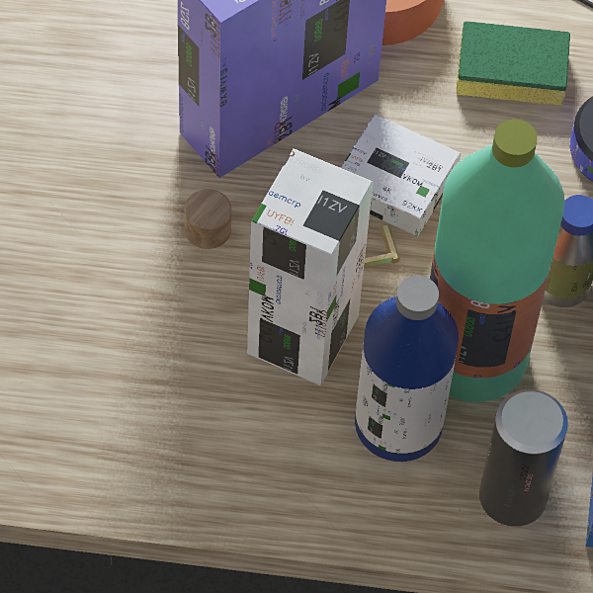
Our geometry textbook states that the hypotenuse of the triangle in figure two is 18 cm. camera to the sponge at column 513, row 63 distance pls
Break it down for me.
True size ~ 9.3 cm
Opposite edges: (459, 57), (568, 69)
Size in the image = sqrt((568 - 459)**2 + (69 - 57)**2) = 110 px
Focal length ~ 2440 px
Depth = focal length * true size / size in the image = 2440 * 9.3 / 110 = 206.3 cm
